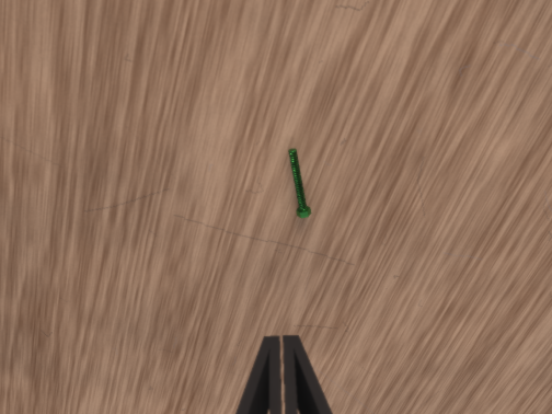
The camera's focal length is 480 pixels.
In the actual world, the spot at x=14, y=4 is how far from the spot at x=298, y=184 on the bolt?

I get 10 centimeters.

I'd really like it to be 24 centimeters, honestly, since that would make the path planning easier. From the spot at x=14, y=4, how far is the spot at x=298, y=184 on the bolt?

About 10 centimeters.

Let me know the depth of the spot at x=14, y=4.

Roughly 14 centimeters.

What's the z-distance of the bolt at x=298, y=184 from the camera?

About 17 centimeters.

